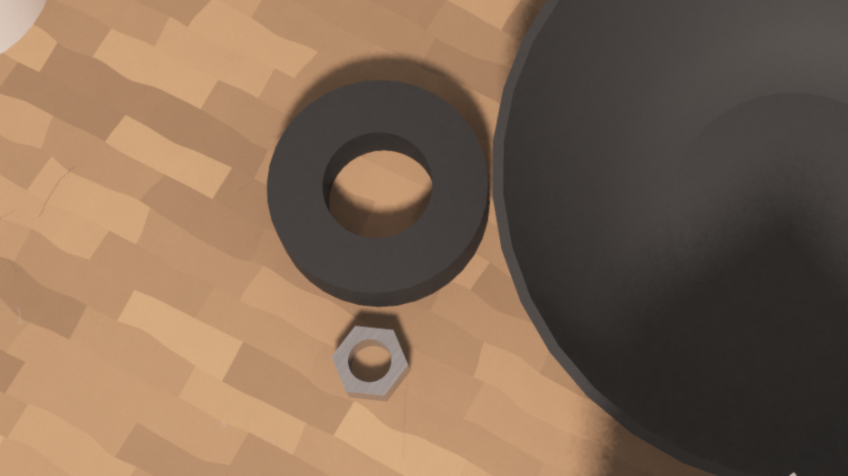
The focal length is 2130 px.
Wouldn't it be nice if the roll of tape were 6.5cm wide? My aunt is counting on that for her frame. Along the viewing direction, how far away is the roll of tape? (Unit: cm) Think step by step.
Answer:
True span ≈ 6.4 cm
Opposite edges: (278, 236), (481, 149)
Span in pixels = √((481 − 278)² + (236 − 149)²) = 221 px
Distance from the camera = focal length × true span / span in pixels = 2130 × 6.4 / 221 = 61.7 cm
